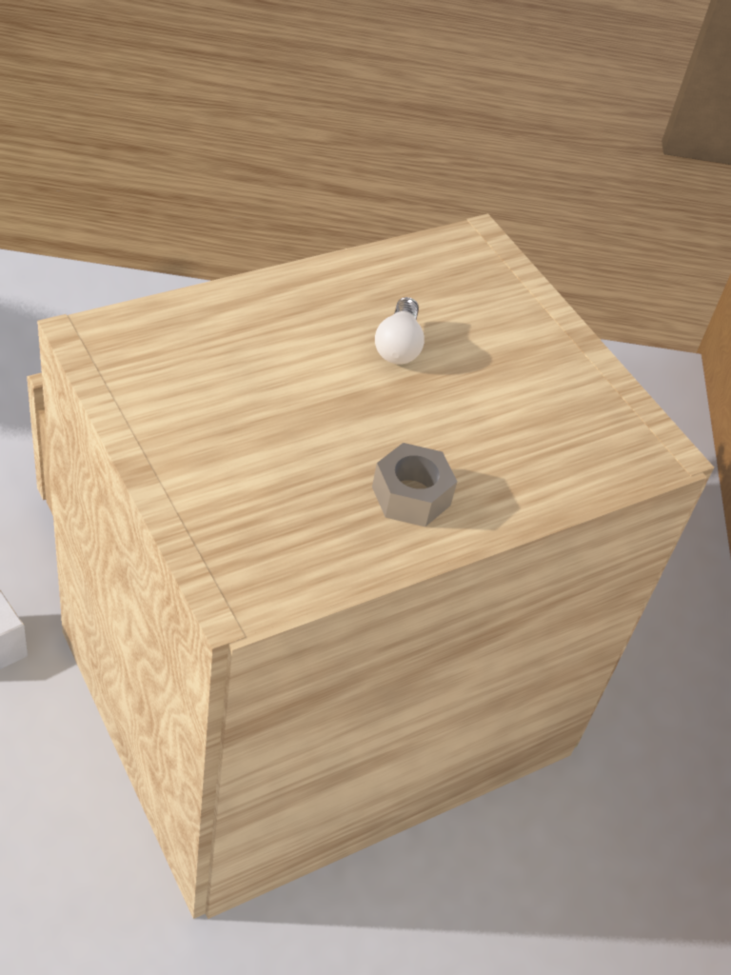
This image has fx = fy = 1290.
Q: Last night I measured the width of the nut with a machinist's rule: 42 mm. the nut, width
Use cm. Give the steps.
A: Real size ≈ 4.2 cm (your figure)
Answer: 4.2 cm
